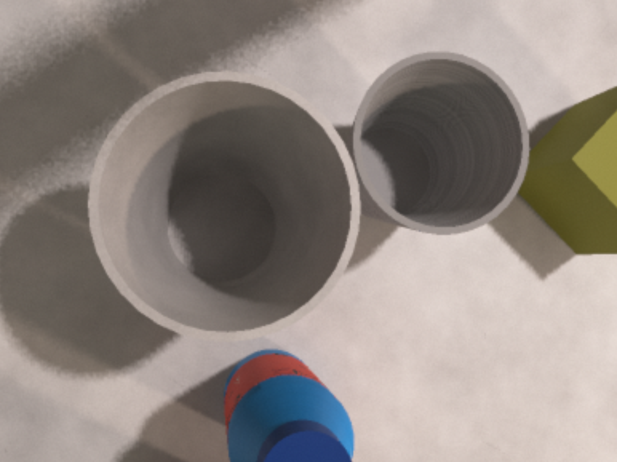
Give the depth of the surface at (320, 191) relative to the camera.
approximately 8.5 in
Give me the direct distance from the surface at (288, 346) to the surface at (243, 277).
approximately 1.7 in
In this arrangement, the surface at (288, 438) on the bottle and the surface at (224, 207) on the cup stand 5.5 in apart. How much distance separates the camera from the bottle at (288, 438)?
approximately 7 in
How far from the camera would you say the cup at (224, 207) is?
approximately 11.4 in
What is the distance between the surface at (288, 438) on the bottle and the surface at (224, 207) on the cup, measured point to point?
5.5 in
